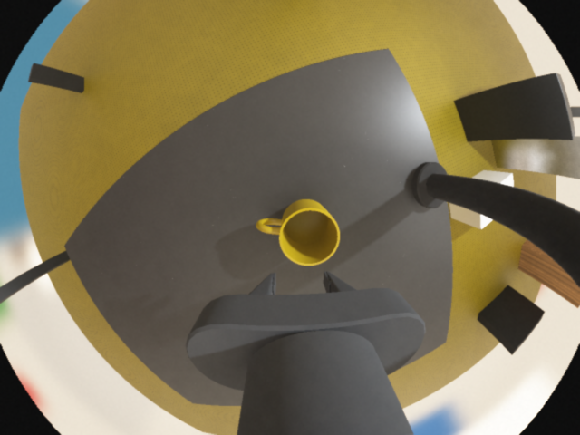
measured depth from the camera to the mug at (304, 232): 34 centimeters
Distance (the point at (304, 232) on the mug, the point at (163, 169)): 29 centimeters
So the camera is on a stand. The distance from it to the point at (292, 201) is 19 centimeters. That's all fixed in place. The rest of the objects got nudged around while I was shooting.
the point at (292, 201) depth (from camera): 19 centimeters
